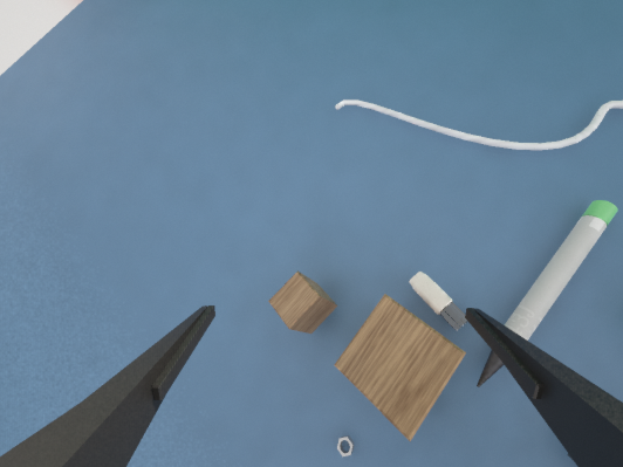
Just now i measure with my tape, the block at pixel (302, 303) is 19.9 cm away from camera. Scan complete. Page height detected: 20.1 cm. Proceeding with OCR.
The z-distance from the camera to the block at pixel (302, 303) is 19.9 cm.
